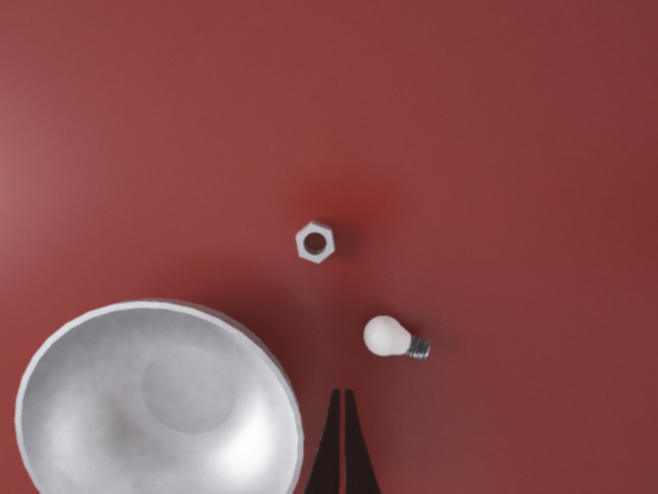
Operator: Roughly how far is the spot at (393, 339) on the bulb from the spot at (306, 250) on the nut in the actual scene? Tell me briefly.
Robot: Roughly 0.067 meters in a straight line.
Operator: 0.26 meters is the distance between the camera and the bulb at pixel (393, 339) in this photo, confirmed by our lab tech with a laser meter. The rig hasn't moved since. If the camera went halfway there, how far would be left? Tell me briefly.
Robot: That would be 0.13 meters.
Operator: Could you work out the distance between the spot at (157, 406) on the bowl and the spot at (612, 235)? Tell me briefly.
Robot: 0.279 meters
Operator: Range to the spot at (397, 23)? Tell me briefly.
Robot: The depth is 0.245 meters.
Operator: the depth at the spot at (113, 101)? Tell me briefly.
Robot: Depth: 0.258 meters.
